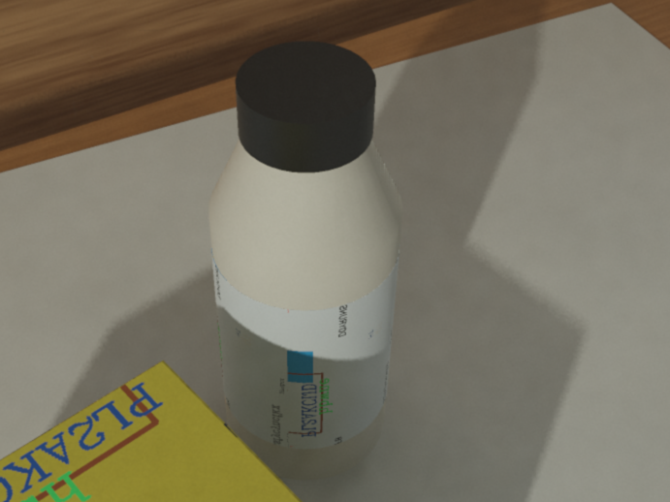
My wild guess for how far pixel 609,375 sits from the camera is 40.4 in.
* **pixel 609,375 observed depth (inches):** 12.6
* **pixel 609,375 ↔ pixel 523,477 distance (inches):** 1.9
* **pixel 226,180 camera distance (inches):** 9.5
